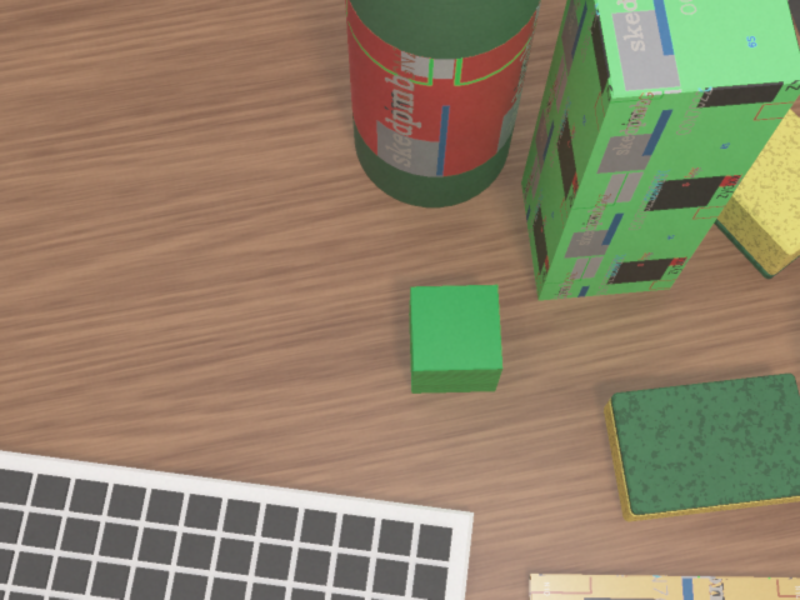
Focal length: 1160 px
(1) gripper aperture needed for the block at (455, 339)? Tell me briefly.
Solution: The width of the block at (455, 339) is 0.044 metres.
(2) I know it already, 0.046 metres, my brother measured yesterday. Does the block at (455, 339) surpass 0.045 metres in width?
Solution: Yes
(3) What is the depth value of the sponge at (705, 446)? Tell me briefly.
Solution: Measured from the camera, the sponge at (705, 446) is 0.592 metres away.
